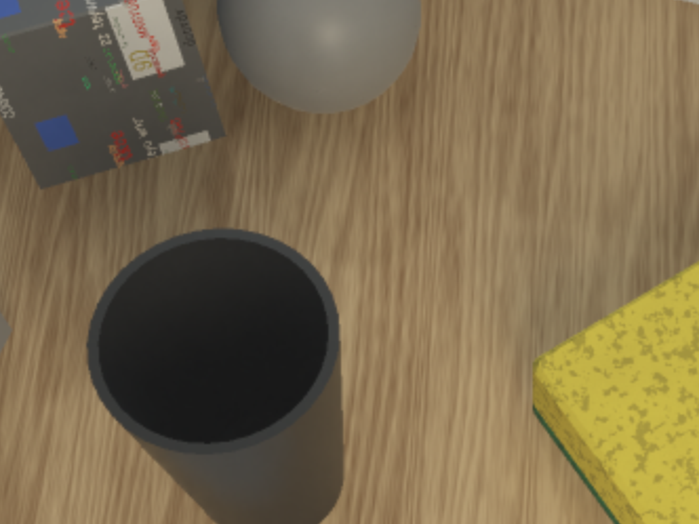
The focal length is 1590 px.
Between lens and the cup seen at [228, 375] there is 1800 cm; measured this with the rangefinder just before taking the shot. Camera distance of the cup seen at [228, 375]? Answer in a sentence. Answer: It looks closer to 48.2 cm, so I'd double-check that 1800 cm.
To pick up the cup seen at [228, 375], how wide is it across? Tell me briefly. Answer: 6.3 cm or so.
